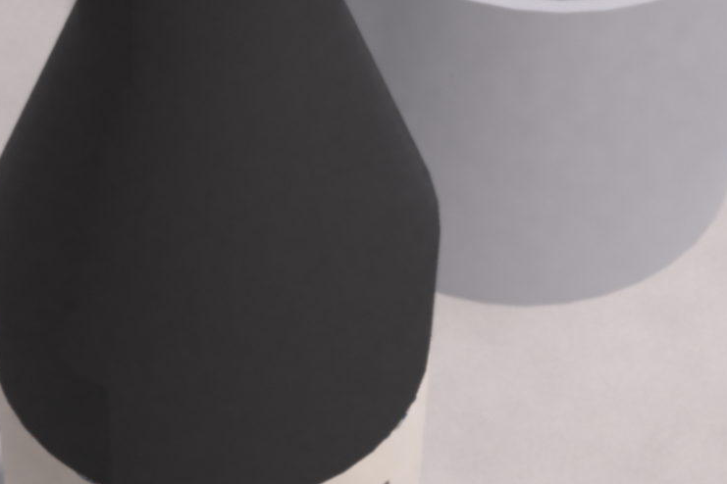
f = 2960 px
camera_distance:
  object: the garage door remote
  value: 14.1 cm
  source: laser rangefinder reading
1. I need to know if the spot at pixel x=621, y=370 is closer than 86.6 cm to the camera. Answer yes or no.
Yes
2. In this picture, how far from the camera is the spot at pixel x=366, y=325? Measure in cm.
37.1 cm
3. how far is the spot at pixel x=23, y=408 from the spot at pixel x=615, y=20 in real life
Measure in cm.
15.1 cm
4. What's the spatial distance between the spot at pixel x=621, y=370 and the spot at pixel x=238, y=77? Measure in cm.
21.7 cm
